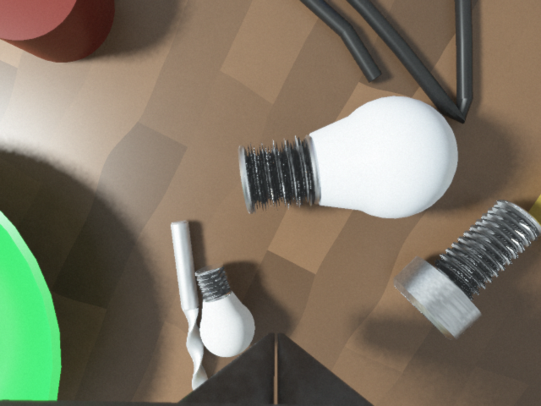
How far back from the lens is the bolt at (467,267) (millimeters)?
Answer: approx. 145 mm
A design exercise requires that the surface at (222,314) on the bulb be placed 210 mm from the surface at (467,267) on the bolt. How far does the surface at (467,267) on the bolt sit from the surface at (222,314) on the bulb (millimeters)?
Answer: approx. 93 mm
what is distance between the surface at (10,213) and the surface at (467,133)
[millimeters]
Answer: approx. 192 mm
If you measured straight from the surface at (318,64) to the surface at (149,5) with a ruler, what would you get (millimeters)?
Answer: approx. 71 mm
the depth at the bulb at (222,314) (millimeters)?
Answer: approx. 150 mm
